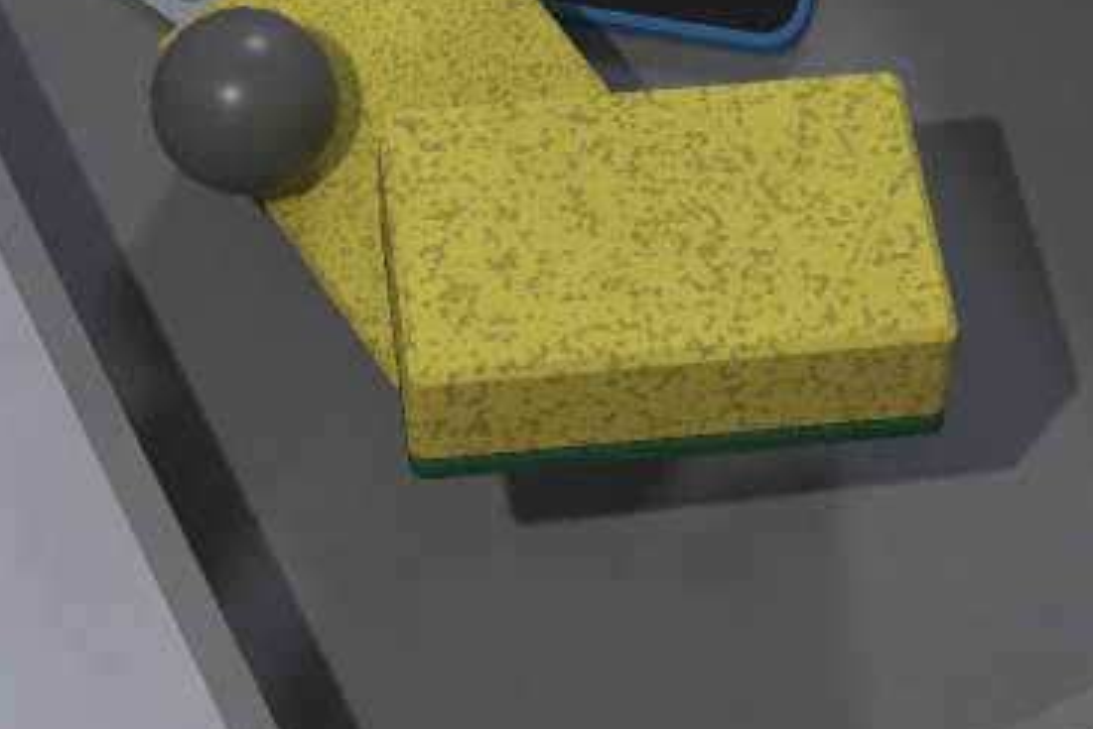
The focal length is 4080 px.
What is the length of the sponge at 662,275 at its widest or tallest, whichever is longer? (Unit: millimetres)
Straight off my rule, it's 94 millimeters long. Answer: 94 millimeters
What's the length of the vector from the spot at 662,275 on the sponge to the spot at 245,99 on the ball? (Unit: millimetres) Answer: roughly 89 millimeters
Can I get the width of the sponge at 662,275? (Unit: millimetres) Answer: roughly 65 millimeters
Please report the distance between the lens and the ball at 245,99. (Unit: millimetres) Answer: roughly 730 millimeters
